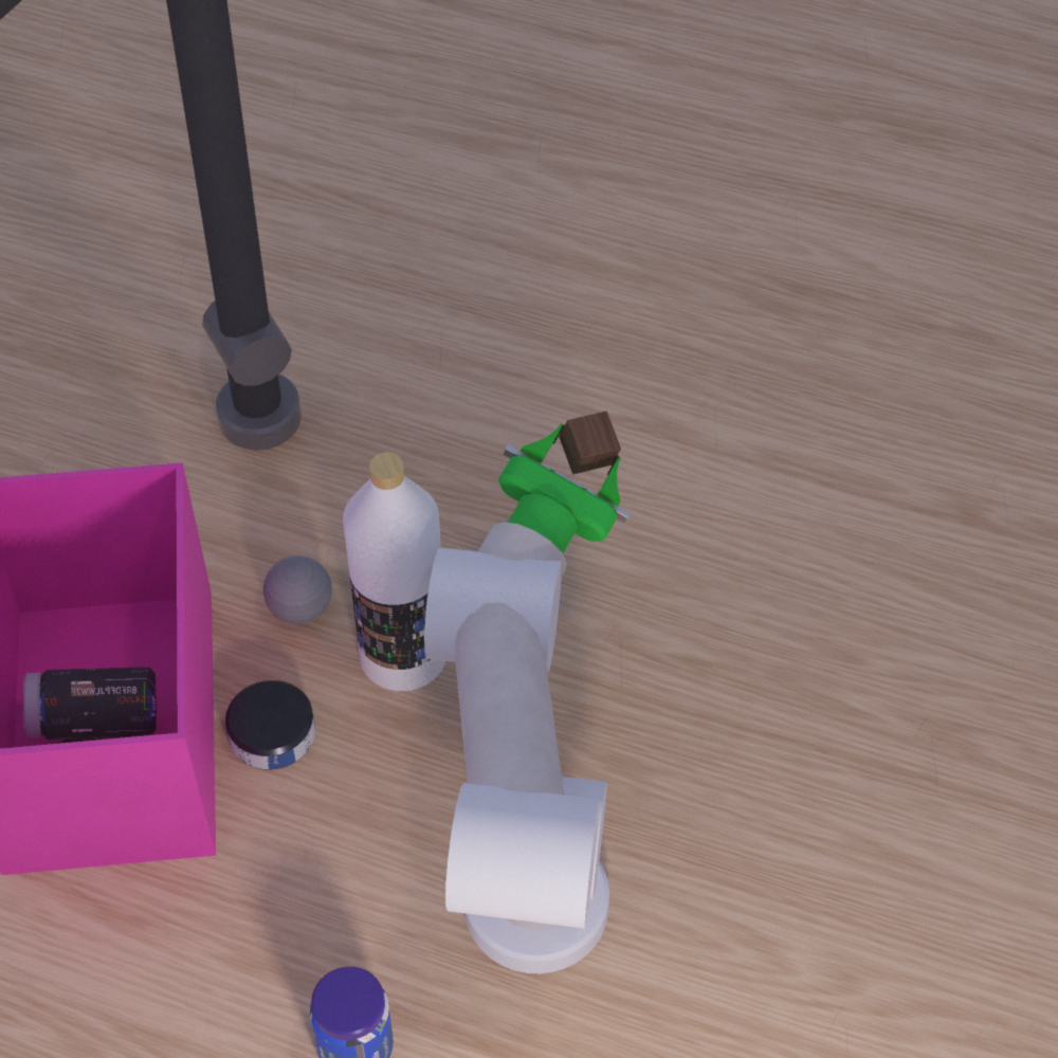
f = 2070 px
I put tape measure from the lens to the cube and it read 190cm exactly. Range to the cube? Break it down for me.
Depth ≈ 190.0 cm (from the question)
No estimate is needed, so the answer is 190.0 cm.
